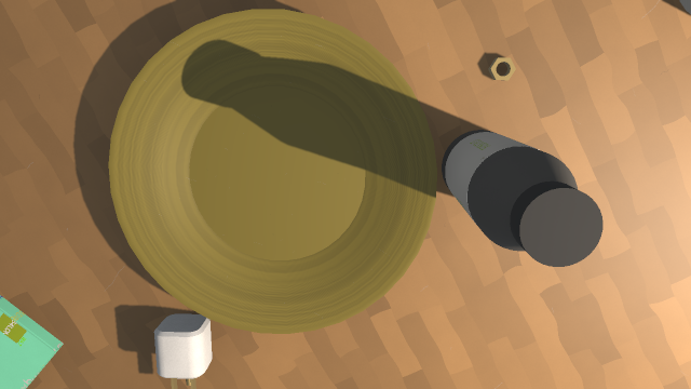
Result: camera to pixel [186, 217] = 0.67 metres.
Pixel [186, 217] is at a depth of 0.67 metres.
